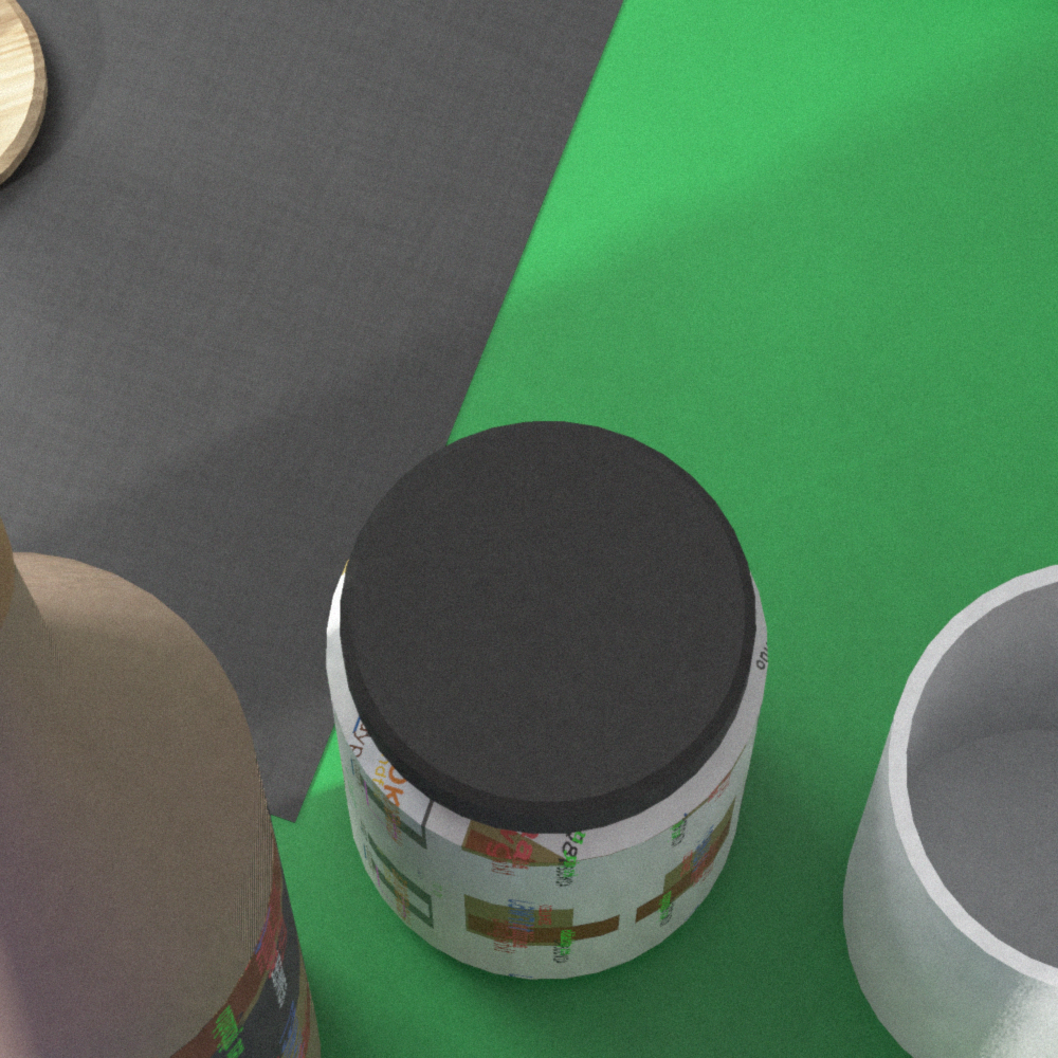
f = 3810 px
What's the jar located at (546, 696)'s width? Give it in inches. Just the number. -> 2.9
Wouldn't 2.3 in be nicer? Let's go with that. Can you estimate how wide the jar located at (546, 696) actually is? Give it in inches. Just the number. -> 2.9
